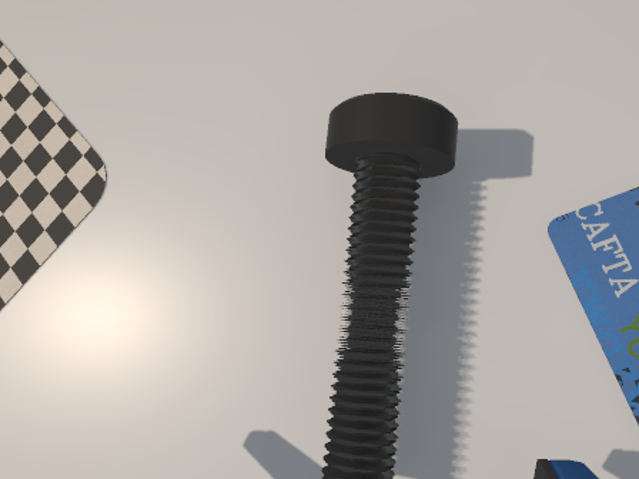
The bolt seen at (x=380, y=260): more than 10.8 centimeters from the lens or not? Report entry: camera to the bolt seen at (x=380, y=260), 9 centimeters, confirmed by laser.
No
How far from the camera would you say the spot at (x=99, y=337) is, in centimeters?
That's 12.1 centimeters.
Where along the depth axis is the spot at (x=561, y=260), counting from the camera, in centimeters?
It's 9.7 centimeters away.
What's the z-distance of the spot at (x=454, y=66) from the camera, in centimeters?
Depth: 10.9 centimeters.
